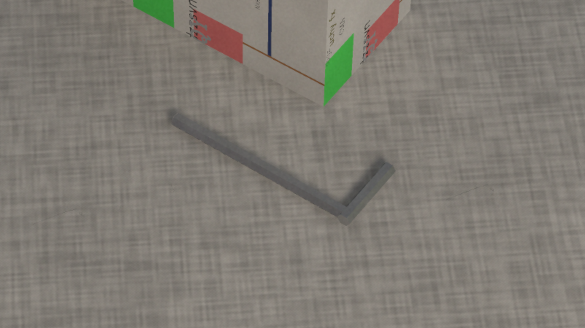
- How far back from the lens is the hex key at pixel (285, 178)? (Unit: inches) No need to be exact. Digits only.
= 34
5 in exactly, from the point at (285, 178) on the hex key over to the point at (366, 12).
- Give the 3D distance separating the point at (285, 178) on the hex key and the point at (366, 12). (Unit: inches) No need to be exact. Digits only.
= 5
